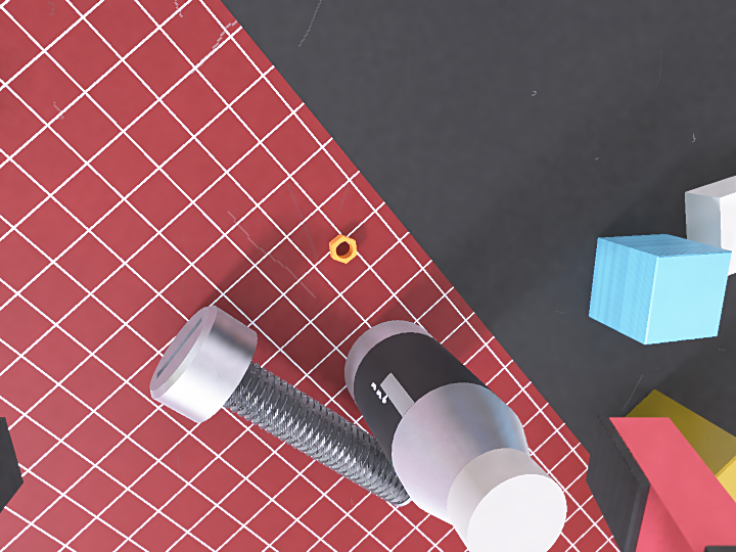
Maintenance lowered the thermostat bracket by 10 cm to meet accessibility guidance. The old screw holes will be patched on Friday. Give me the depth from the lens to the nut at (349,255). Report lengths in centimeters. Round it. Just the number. 23
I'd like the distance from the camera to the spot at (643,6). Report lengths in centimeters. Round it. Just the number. 24
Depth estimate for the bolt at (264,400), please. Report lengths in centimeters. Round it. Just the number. 21
